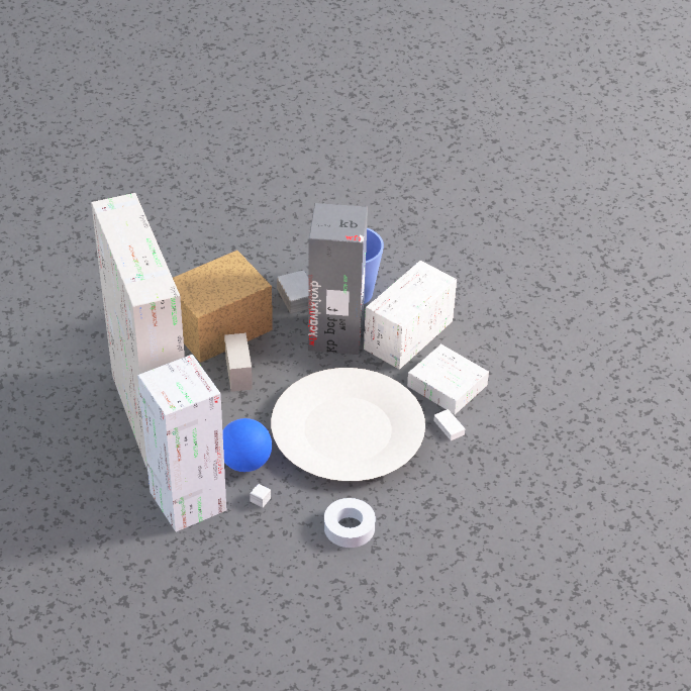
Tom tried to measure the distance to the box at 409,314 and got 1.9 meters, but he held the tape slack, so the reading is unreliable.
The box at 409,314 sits 2 meters from the camera.
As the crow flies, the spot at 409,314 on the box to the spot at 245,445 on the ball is 0.3 meters.
